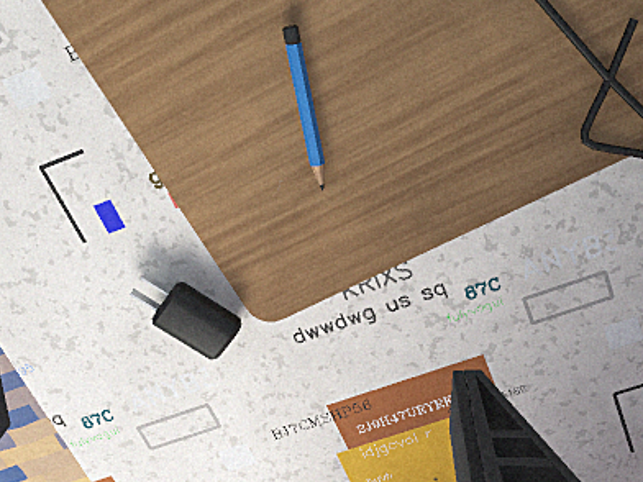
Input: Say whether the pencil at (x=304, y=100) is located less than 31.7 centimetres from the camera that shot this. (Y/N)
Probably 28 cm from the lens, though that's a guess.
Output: N
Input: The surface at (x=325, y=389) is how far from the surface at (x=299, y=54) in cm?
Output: 20.9 centimetres
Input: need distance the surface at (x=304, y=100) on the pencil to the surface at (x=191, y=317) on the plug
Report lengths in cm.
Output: 14.2 centimetres
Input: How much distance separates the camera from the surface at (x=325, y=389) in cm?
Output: 46.4 centimetres
